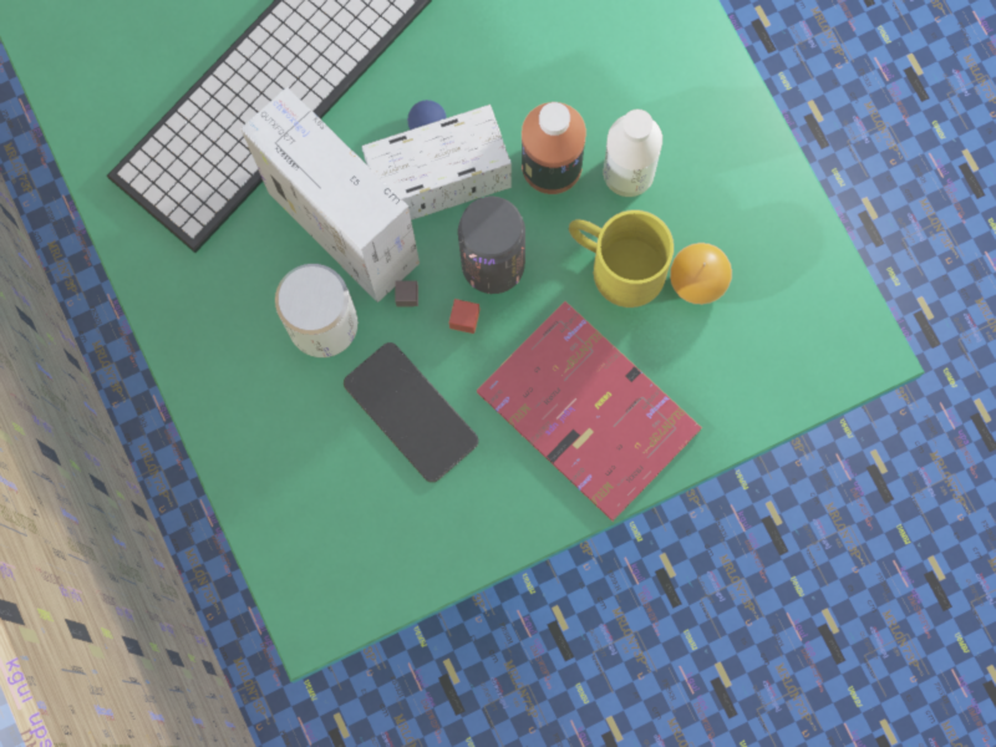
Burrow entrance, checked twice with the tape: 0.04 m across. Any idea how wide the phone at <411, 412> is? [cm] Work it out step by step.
Distance ≈ 182.0 cm
Edge pixels: (386, 433), (435, 390)
Span in pixels = sqrt((435 - 386)^2 + (433 - 390)^2) = 65 px
Focal length ≈ 1730 px
Physical span = distance * span in pixels / focal length = 182.0 * 65 / 1730 = 6.8 cm
